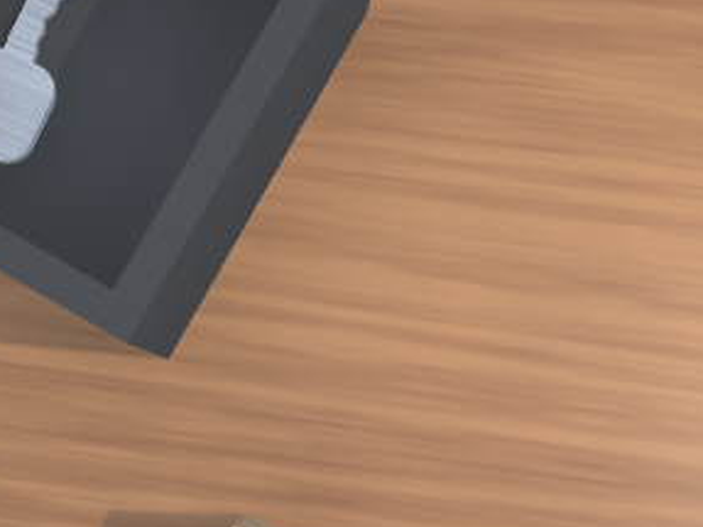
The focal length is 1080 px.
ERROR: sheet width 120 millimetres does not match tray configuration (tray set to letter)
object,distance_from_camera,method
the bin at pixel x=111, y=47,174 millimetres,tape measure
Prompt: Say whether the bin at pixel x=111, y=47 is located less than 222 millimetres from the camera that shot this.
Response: yes

